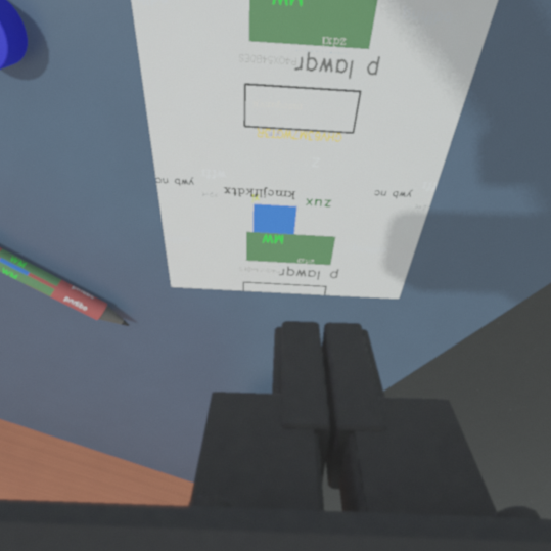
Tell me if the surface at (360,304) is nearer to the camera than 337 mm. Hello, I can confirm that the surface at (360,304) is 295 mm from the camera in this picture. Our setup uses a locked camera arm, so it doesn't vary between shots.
Yes
